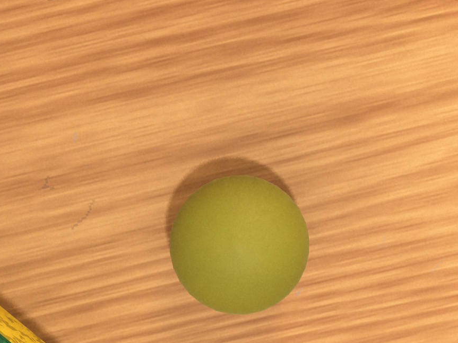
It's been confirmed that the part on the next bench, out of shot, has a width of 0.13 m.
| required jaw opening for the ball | 0.04 m |
